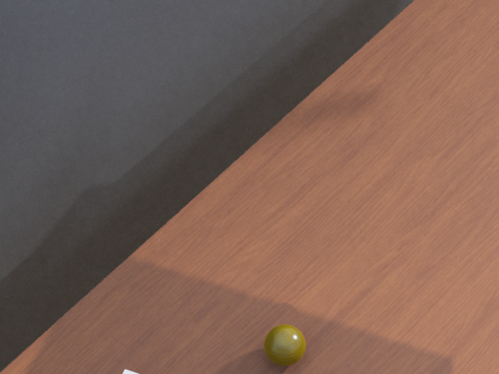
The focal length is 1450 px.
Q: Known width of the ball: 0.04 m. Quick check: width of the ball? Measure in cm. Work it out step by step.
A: Physical size ≈ 4.0 cm (as stated)
No estimate is needed, so the answer is 4.0 cm.
